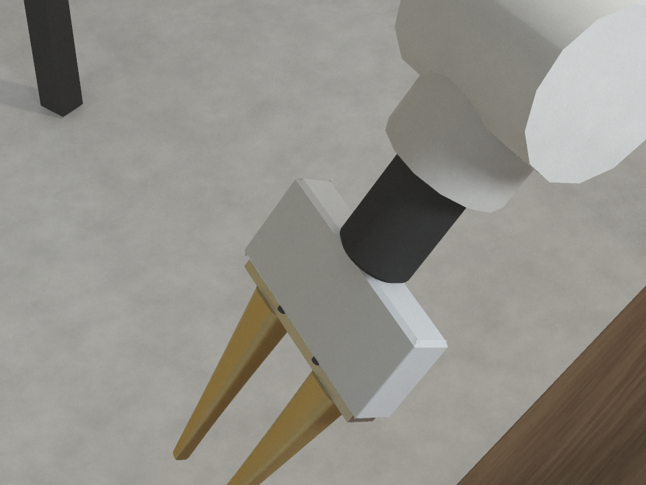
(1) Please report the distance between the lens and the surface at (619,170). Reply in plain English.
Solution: The distance between the lens and the surface at (619,170) is 92.6in.
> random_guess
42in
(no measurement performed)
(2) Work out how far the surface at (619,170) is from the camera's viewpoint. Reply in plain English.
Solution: The camera sees the surface at (619,170) at a depth of 92.6in.
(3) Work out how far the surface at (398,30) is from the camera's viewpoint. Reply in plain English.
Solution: The camera sees the surface at (398,30) at a depth of 29in.
